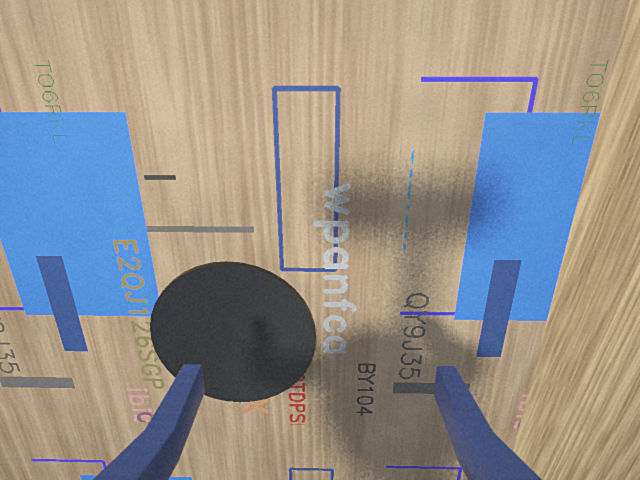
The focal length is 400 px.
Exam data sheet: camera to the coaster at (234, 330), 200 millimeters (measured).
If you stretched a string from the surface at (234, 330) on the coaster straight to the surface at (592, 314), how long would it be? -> 176 millimeters
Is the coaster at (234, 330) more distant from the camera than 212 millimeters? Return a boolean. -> False
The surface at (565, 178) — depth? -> 170 millimeters
